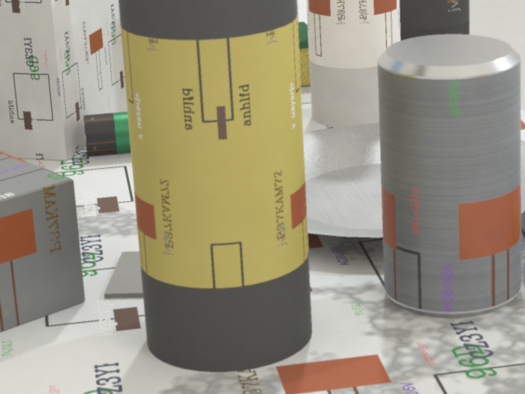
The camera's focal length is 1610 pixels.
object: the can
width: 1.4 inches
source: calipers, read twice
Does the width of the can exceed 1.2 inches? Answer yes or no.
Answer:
Yes
